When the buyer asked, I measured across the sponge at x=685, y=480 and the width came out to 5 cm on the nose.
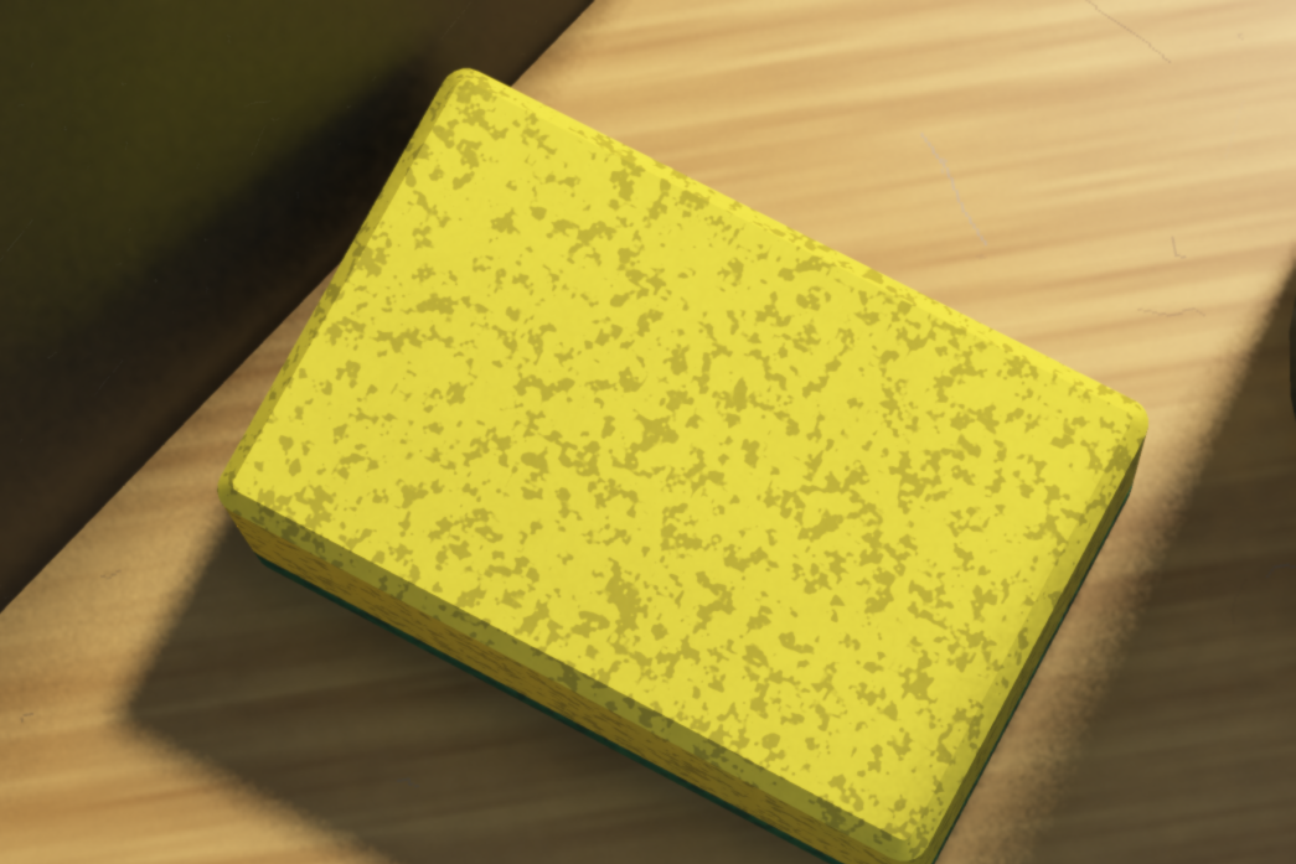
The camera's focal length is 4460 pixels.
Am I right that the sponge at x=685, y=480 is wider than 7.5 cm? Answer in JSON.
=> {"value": false}
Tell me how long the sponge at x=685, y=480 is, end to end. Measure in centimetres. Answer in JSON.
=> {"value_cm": 7.2}
